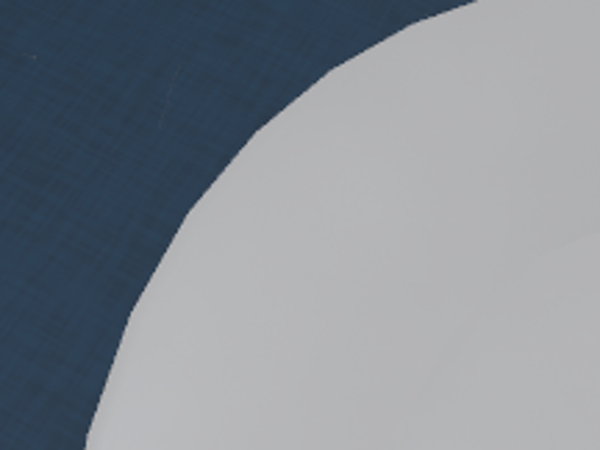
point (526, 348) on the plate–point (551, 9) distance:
0.079 meters.
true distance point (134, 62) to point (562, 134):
0.105 meters.
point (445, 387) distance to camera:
0.152 meters.
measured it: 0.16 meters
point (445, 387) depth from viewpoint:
0.16 meters.
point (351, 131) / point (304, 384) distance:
0.058 meters.
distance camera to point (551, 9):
0.186 meters.
